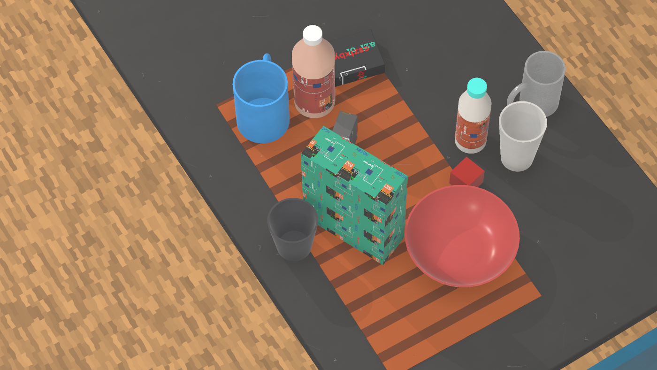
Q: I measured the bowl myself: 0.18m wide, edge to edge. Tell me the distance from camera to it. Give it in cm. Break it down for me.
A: Real size: about 18.0 cm (from the question)
Endpoints: (405, 236), (519, 236)
Apparent size = 519 - 405 = 114 px
Focal length: about 1780 px
Distance from the camera = focal length * real size / apparent size = 1780 * 18.0 / 114 = 281.1 cm
